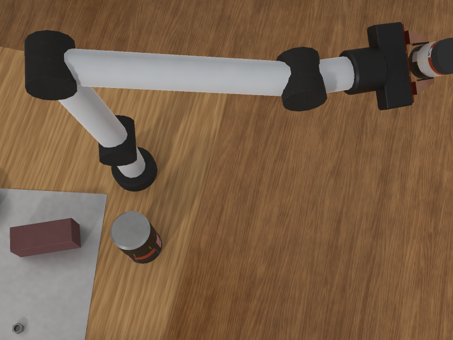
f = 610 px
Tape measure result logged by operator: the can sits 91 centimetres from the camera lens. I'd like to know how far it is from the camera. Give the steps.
Depth = 91.0 cm (as stated)
Answer: 91.0 cm
